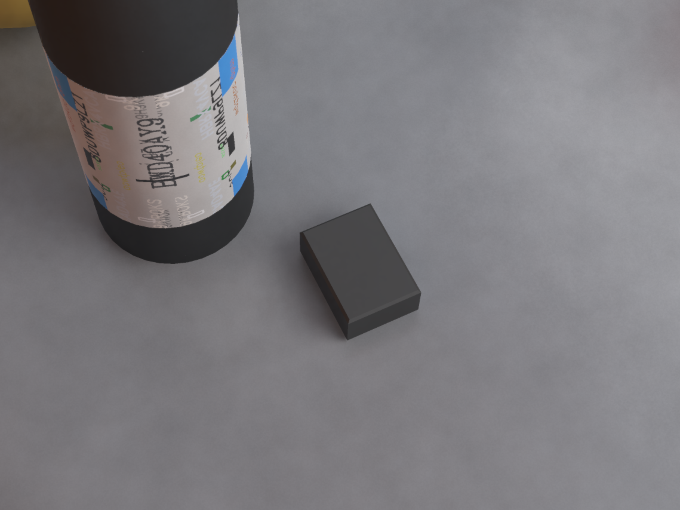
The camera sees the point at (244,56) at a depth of 71.1 centimetres.
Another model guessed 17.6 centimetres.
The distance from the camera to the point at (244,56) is 71.1 centimetres.
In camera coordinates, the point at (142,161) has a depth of 55.5 centimetres.
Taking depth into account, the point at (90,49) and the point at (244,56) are 23.6 centimetres apart.
